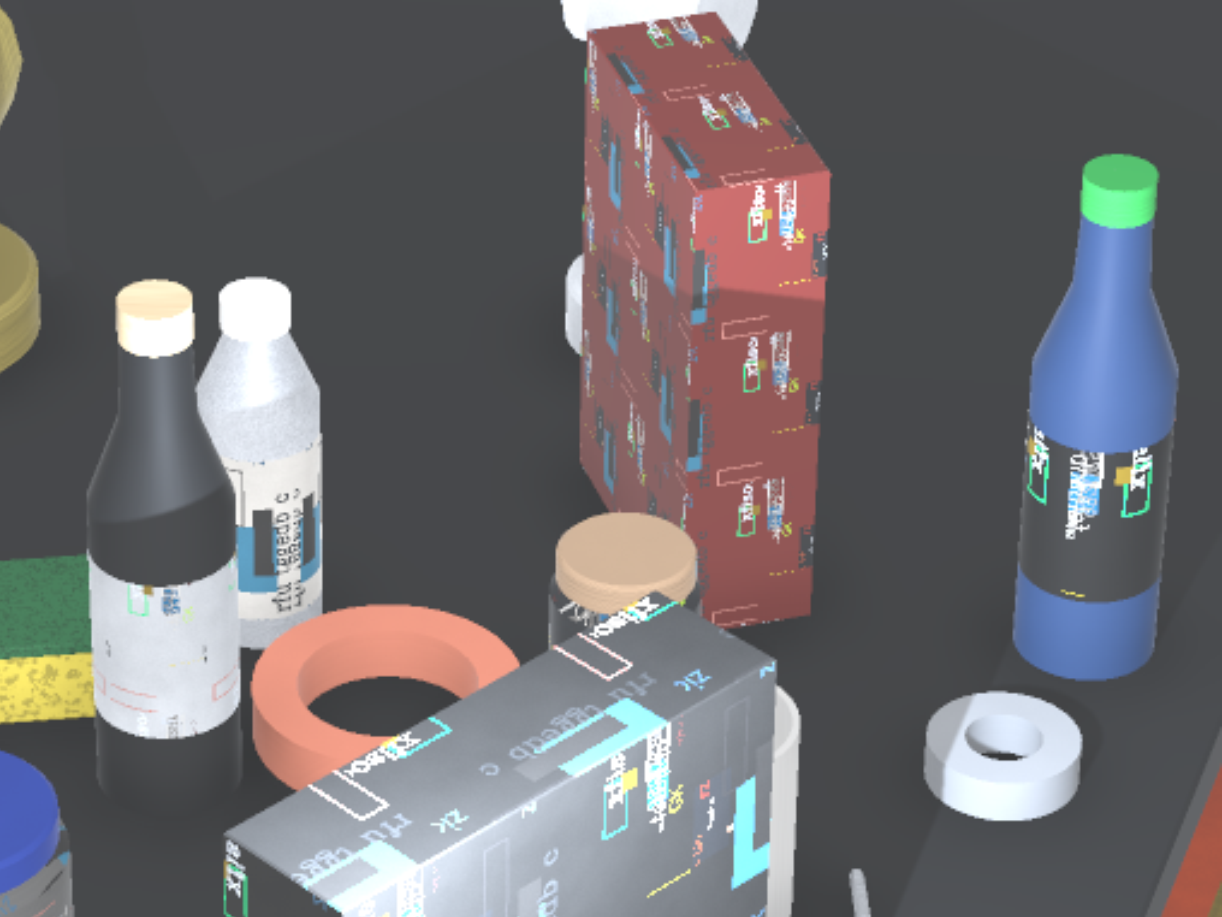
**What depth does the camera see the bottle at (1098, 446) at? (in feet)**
7.3 ft

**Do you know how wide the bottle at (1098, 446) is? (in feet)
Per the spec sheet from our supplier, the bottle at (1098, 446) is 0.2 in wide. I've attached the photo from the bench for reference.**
Roughly 0.2 ft. The 0.2 in figure must have the wrong number or unit.

